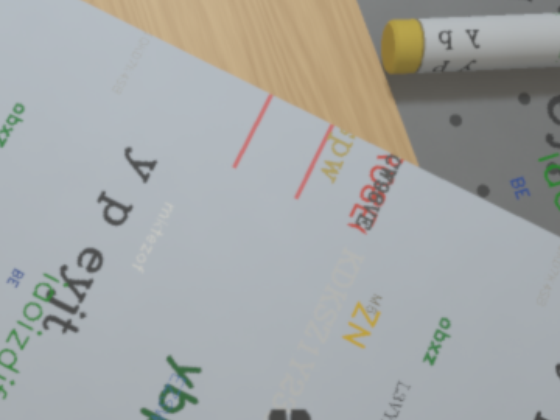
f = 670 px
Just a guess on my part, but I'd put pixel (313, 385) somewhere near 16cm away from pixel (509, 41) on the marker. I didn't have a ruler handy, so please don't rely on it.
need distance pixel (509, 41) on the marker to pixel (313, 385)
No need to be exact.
roughly 12cm
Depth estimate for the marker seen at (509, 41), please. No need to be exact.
roughly 21cm
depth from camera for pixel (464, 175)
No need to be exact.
roughly 22cm
